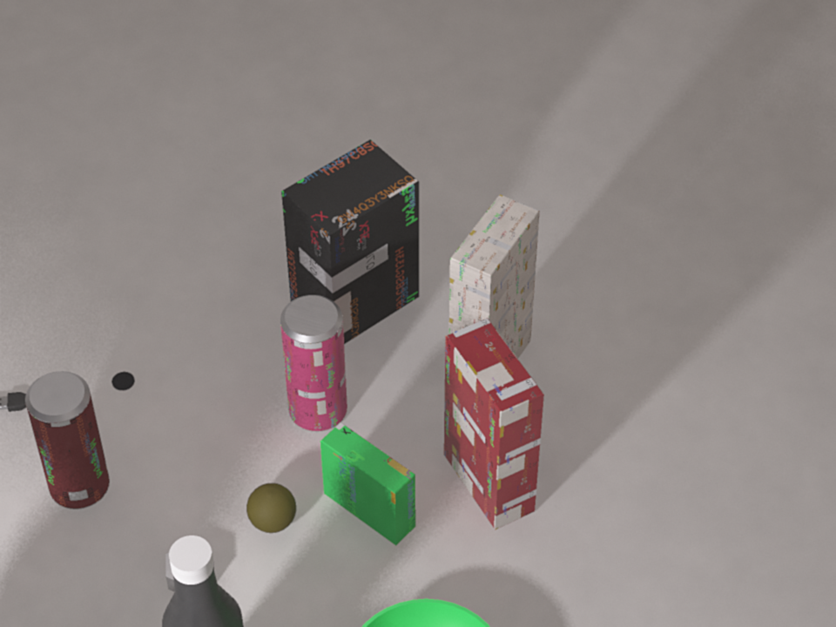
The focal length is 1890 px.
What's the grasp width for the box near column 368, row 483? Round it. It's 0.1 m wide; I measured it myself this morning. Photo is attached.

0.1 m.

